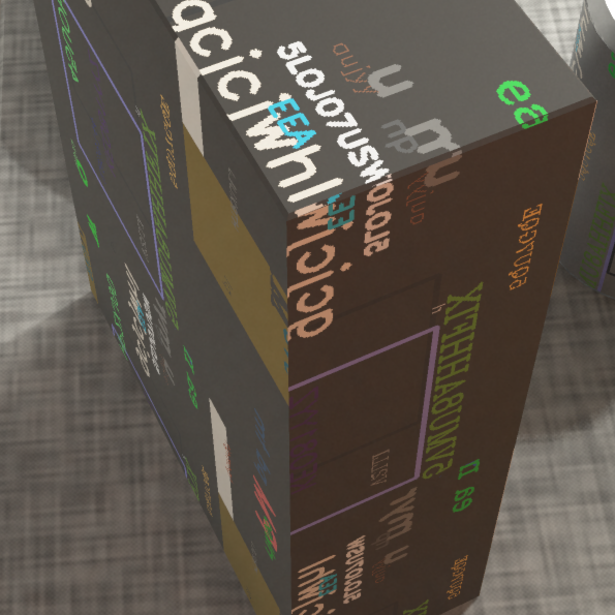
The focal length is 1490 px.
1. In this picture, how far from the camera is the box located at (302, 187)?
9.9 inches
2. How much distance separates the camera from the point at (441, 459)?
13.9 inches
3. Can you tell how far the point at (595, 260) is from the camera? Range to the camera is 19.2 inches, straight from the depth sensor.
19.2 inches
